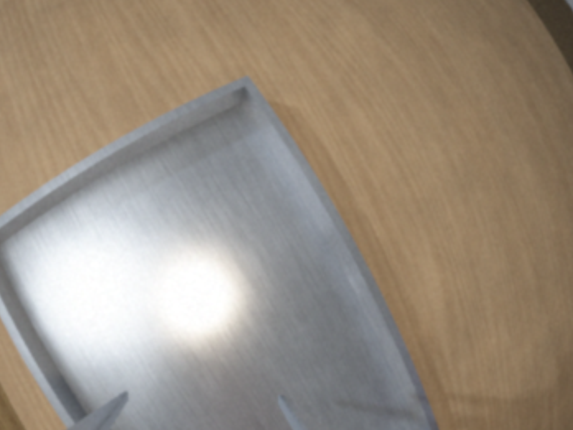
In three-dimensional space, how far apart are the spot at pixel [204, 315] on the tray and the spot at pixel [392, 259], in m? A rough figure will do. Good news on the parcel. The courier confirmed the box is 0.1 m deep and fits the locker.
0.15 m.

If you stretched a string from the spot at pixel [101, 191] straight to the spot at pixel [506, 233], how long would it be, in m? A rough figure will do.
0.37 m.

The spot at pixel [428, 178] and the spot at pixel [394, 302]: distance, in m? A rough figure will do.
0.11 m.

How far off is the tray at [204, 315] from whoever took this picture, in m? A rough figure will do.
0.22 m.

